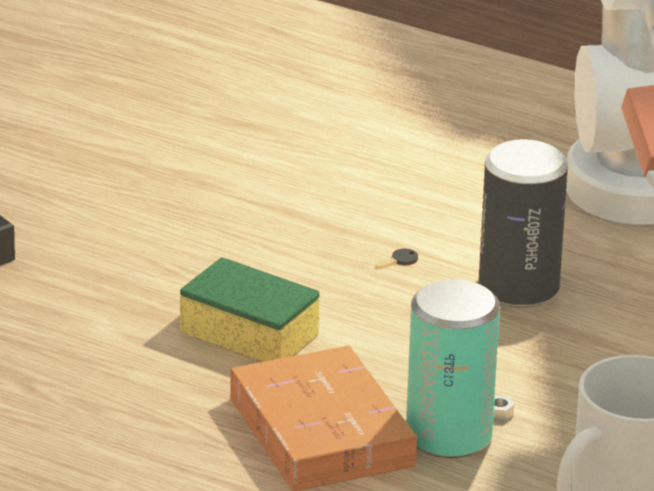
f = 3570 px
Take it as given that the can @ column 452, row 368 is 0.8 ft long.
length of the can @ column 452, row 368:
0.8 ft
